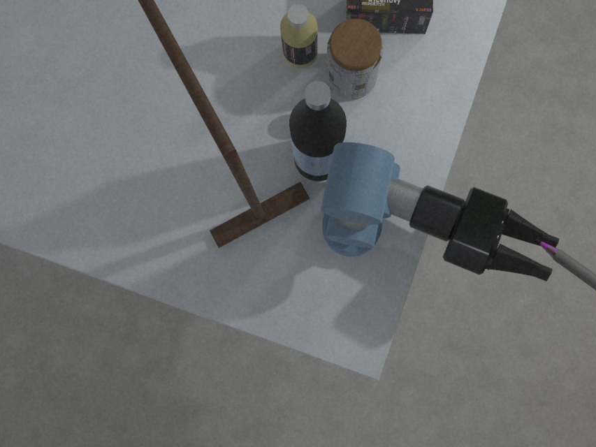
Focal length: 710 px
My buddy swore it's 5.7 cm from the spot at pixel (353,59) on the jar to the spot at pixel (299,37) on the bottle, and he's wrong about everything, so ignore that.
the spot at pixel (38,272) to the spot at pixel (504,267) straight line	125.4 cm
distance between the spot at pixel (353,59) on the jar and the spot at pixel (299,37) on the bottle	9.3 cm
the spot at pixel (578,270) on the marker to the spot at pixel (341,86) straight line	43.7 cm
